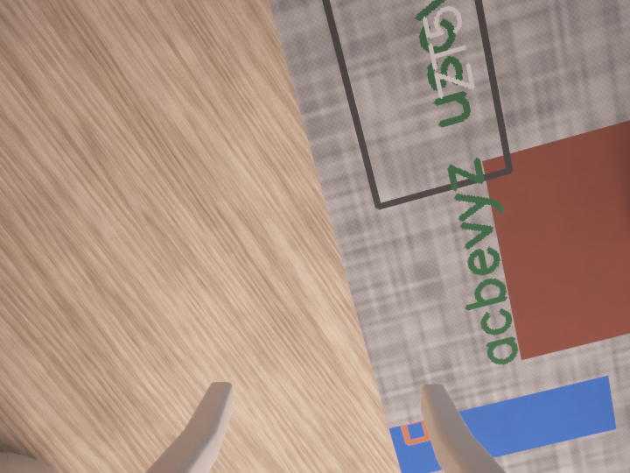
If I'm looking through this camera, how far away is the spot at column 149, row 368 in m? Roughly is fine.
0.29

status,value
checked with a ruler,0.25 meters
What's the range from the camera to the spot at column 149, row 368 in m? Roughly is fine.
0.25

